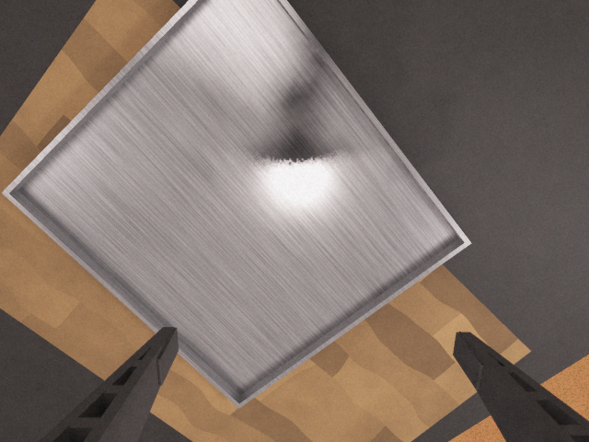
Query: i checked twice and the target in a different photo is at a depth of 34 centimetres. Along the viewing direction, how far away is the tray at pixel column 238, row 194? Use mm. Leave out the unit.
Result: 276
